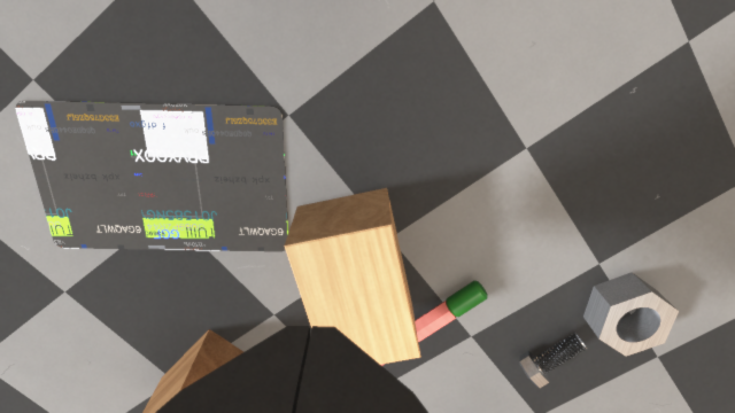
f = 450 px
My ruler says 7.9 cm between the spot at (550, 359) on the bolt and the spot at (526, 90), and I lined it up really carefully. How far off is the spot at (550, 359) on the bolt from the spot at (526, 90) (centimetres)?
The straight-line distance between the spot at (550, 359) on the bolt and the spot at (526, 90) is 7.9 cm.
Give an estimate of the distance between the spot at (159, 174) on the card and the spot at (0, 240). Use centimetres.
The direct distance between the spot at (159, 174) on the card and the spot at (0, 240) works out to 5 cm.
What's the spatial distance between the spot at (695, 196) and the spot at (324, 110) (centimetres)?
The distance from the spot at (695, 196) to the spot at (324, 110) is 10 cm.
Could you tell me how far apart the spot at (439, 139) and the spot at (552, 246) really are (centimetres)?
Measured in 3D, the distance from the spot at (439, 139) to the spot at (552, 246) is 4.5 cm.
